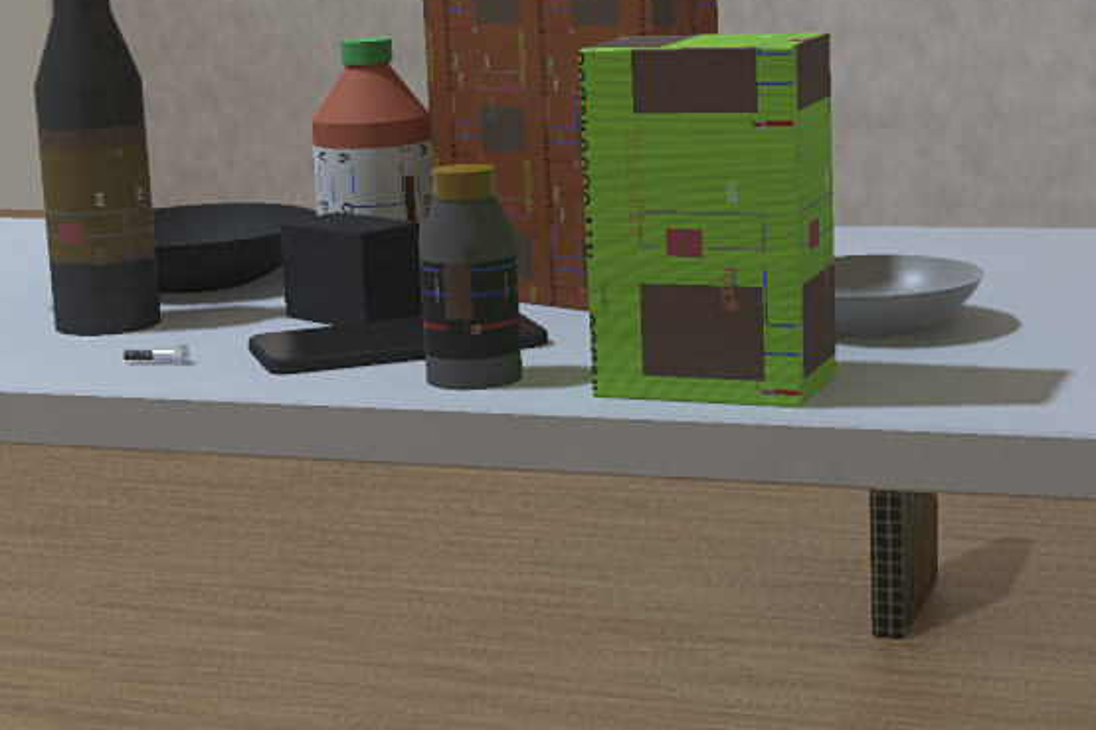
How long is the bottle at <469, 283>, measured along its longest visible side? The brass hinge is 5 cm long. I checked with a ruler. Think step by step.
Depth ≈ 112.1 cm
Edge pixels: (463, 164), (474, 387)
Apparent size = √((474 − 463)² + (387 − 164)²) = 223 px
Focal length ≈ 2350 px
Actual size = depth × apparent size ÷ focal length = 112.1 × 223 ÷ 2350 = 10.6 cm
